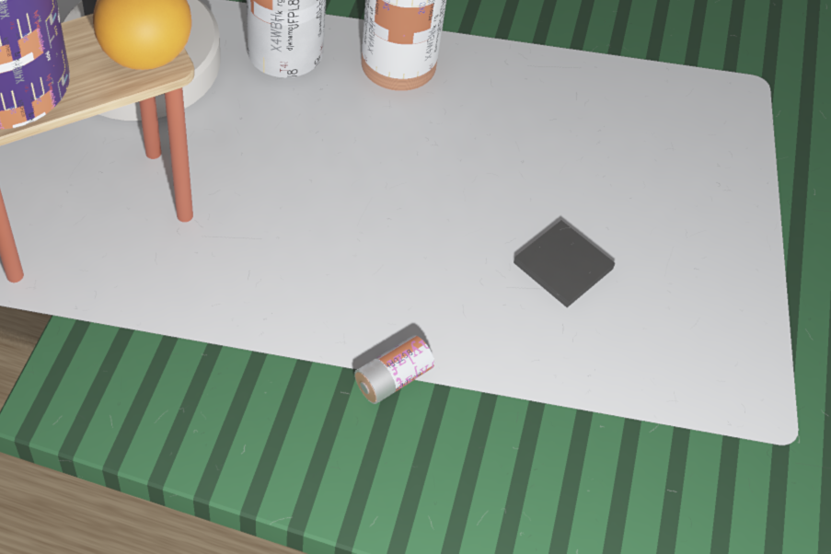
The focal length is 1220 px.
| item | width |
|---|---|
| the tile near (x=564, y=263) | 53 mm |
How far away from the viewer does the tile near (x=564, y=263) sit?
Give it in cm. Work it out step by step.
Real size: about 5.3 cm, as given
Edges: (536, 239), (592, 286)
Size in pixels = sqrt((592 - 536)^2 + (286 - 239)^2) = 73 px
Distance from the camera = focal length * real size / size in pixels = 1220 * 5.3 / 73 = 88.6 cm
